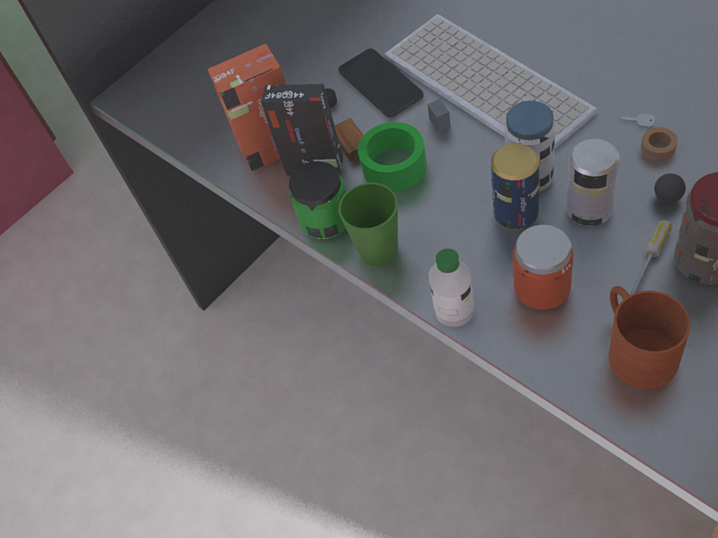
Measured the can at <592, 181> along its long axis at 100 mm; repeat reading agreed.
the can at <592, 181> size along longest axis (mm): 100
